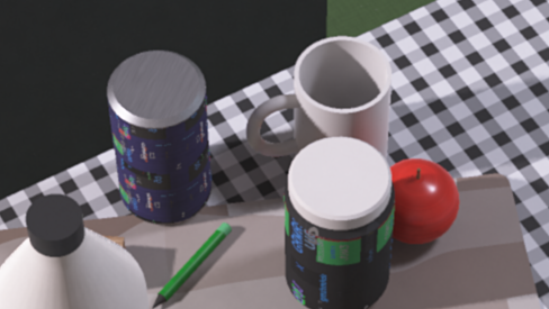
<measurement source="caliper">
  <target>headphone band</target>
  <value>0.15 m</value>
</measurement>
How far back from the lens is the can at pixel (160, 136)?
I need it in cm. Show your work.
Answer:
Physical size ≈ 6.3 cm
Endpoints: (113, 140), (207, 134)
Size in the image = √((207 - 113)² + (140 - 134)²) = 94 px
Focal length ≈ 2010 px
Distance from the camera = focal length × physical size / size in the image = 2010 × 6.3 / 94 = 134.7 cm
